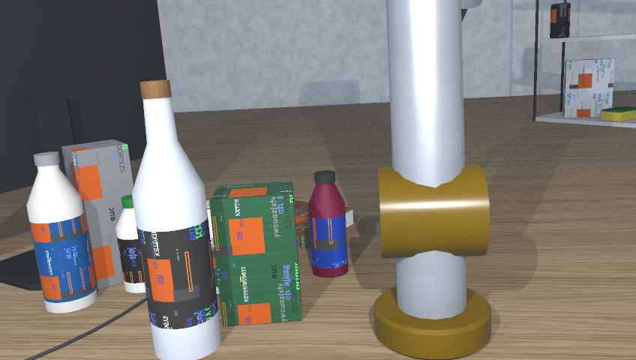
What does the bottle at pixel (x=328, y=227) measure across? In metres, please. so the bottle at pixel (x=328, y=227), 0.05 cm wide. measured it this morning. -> About 0.05 m, going by the photo. Is 0.05 cm a typo?
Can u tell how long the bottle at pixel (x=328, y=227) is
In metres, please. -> about 0.155 m
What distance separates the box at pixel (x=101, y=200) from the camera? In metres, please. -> about 0.803 m
